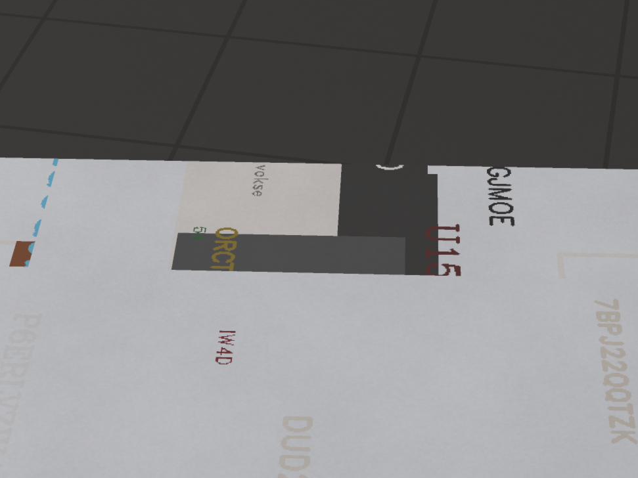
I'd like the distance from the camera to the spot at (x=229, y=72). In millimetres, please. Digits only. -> 454
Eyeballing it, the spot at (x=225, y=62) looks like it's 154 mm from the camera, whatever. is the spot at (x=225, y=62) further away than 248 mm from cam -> Yes.
